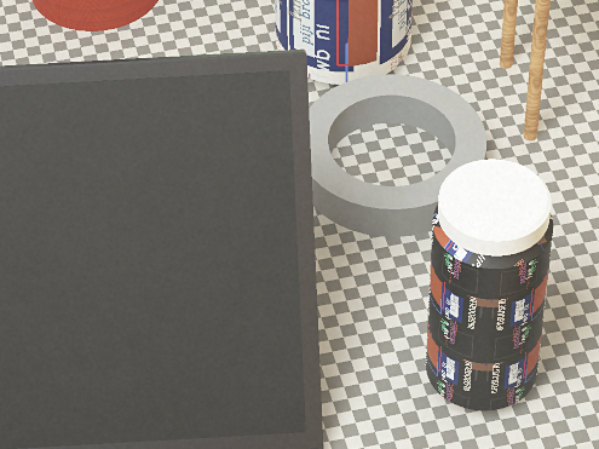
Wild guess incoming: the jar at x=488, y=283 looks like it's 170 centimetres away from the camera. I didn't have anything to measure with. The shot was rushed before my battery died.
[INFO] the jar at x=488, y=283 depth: 110.6 centimetres
